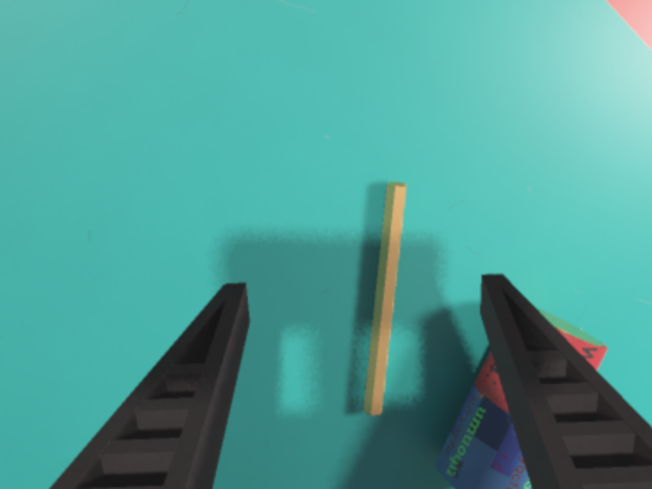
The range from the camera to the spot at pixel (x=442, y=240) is 24.1 centimeters.
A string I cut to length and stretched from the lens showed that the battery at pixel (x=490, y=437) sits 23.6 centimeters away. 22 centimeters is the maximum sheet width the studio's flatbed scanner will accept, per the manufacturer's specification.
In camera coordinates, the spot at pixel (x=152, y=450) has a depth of 9.7 centimeters.
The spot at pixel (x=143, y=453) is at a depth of 9.6 centimeters.
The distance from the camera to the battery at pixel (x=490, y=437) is 23.6 centimeters.
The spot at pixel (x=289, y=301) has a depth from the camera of 23.3 centimeters.
